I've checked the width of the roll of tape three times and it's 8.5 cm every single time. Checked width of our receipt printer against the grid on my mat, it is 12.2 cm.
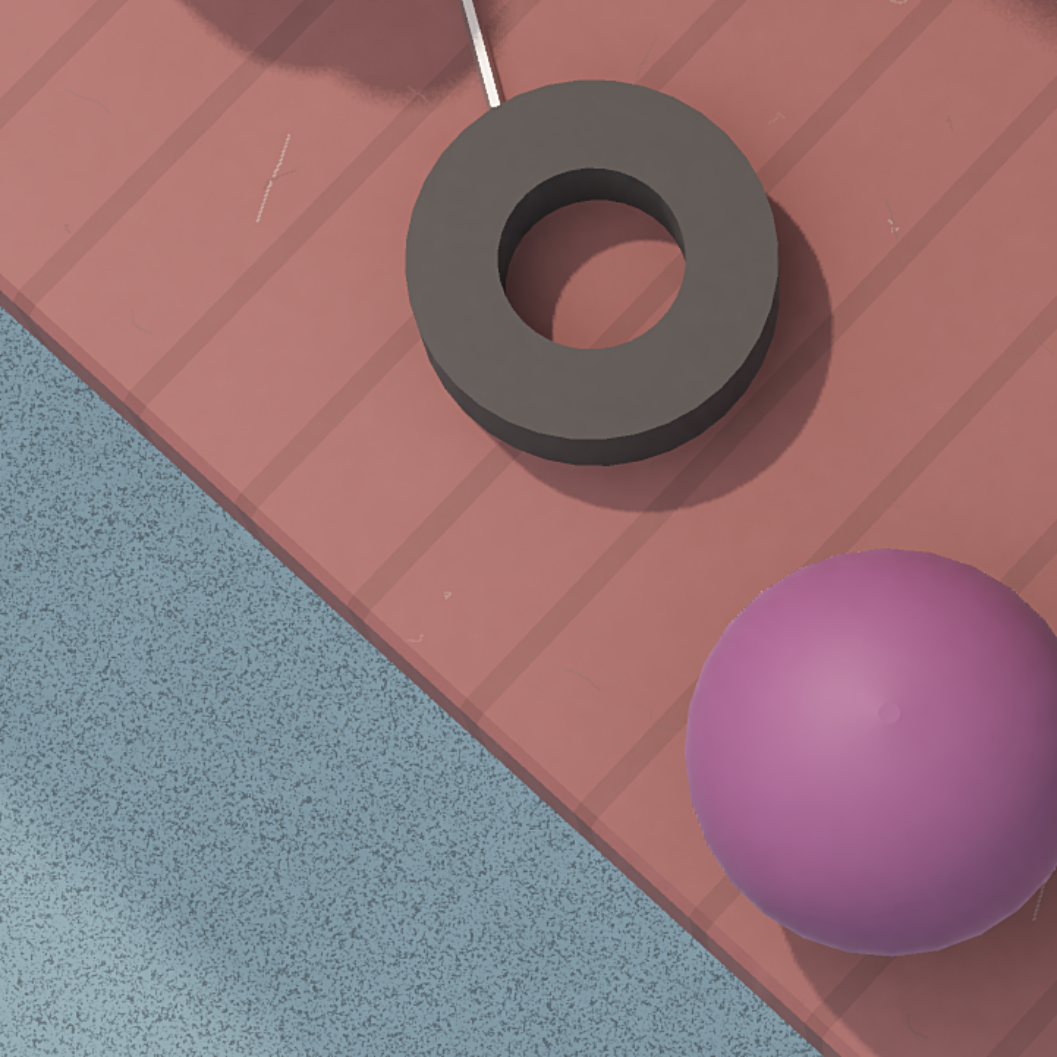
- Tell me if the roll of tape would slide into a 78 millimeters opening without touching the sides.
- Nope.
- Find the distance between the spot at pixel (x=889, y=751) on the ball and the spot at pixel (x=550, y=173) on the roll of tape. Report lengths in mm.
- 178 millimeters.
